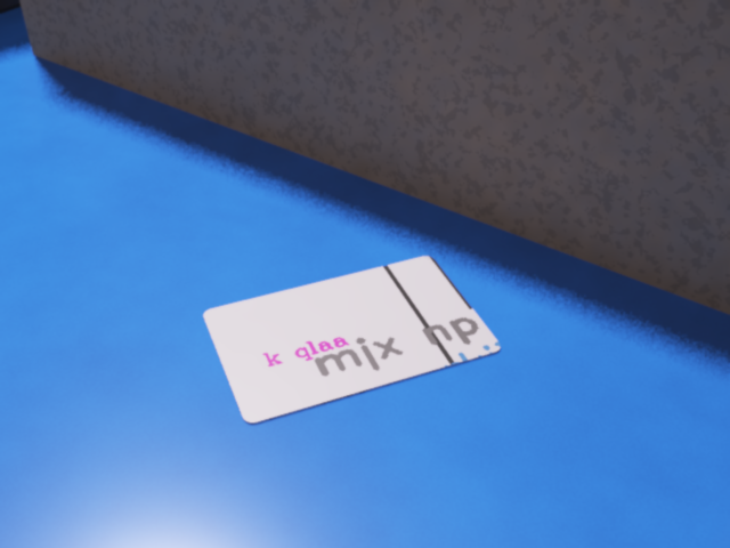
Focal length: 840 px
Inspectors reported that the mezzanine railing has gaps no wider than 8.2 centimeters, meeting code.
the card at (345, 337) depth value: 27.4 centimeters
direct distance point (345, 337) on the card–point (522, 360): 5.8 centimeters
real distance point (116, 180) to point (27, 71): 12.3 centimeters
